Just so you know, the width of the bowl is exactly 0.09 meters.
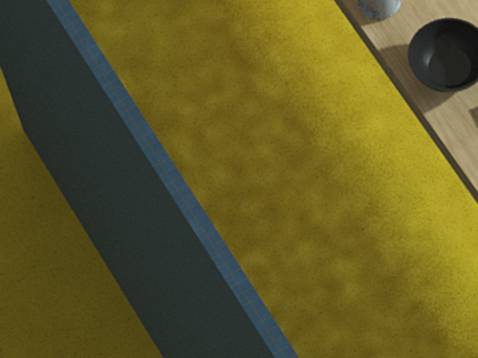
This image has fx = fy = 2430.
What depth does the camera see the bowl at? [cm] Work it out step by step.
Physical span ~ 9.0 cm, as given
Opposite edges: (421, 82), (477, 26)
Span in pixels = sqrt((477 - 421)**2 + (82 - 26)**2) = 79 px
Distance = focal length * physical span / span in pixels = 2430 * 9.0 / 79 = 276.8 cm
